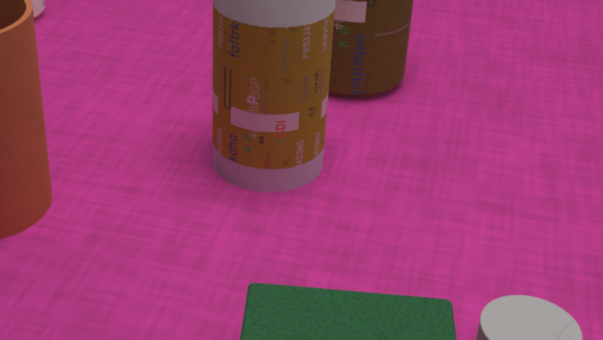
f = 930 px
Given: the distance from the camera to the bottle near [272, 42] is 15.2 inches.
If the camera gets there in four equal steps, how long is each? 3.8 inches.
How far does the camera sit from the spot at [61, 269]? 14.7 inches.
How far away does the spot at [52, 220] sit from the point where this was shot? 15.7 inches.
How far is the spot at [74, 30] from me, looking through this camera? 22.2 inches.
